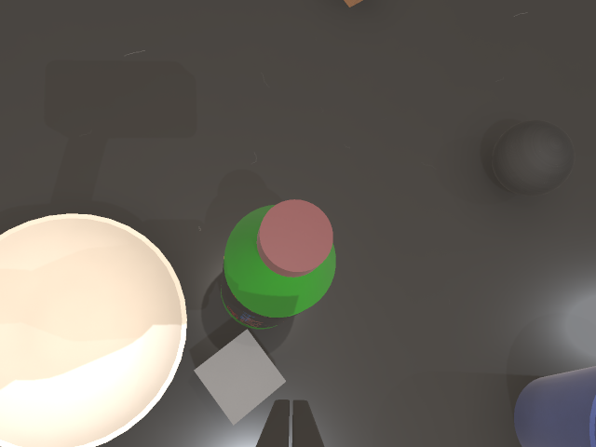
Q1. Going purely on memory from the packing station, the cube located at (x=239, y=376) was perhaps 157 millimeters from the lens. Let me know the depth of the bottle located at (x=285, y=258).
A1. 201 millimeters

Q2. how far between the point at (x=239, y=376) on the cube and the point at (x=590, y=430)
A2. 192 millimeters

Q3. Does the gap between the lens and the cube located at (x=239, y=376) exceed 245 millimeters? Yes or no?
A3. yes

